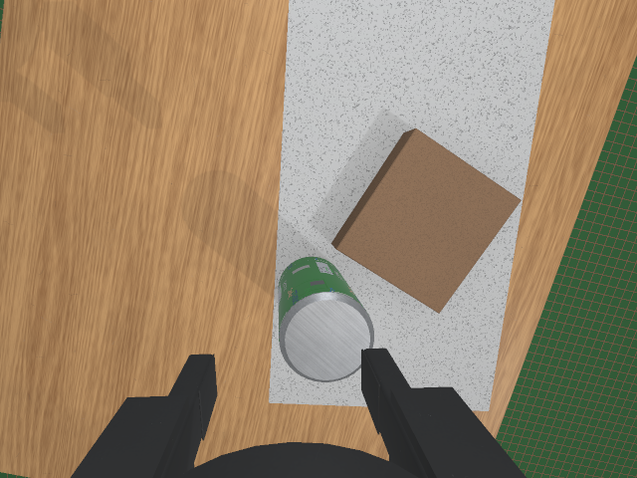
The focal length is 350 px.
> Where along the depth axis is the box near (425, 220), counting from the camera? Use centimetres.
32.9 cm.
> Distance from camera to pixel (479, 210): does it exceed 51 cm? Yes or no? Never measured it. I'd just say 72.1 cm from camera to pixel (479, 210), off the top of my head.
No.
